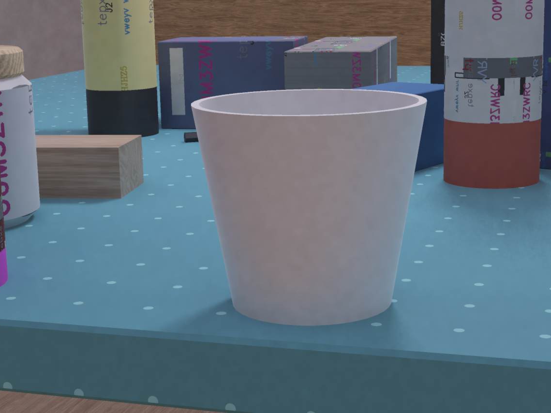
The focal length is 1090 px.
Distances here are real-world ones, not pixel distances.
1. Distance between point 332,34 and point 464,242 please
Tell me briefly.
From point 332,34 to point 464,242 it is 3771 millimeters.
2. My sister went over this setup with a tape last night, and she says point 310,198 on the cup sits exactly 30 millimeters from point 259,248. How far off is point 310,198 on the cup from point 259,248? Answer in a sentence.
The distance from point 310,198 on the cup to point 259,248 is 30 millimeters.
